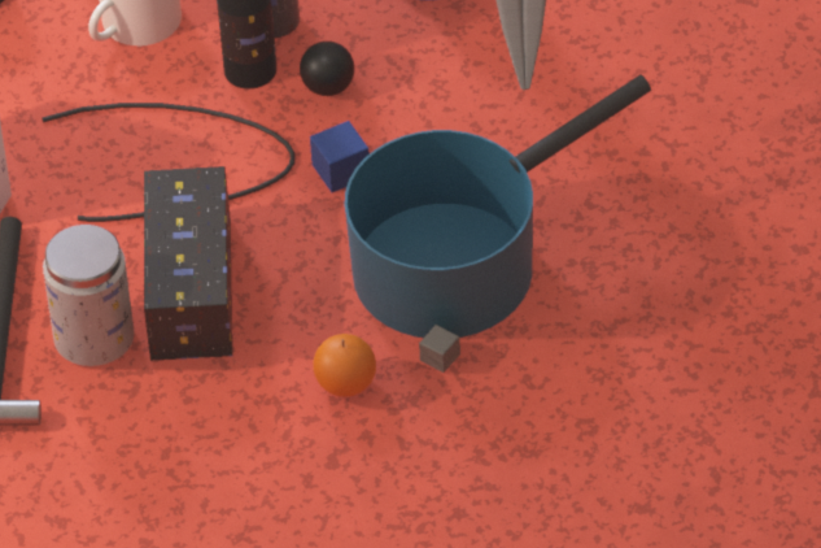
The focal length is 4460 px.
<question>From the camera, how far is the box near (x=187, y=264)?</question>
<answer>Estimated at 471 cm.</answer>
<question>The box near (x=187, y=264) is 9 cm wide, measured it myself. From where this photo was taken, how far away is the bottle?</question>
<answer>It's 488 cm away.</answer>
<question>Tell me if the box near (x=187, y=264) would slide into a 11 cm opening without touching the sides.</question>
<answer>yes</answer>
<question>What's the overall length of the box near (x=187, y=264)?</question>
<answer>21 cm end to end.</answer>
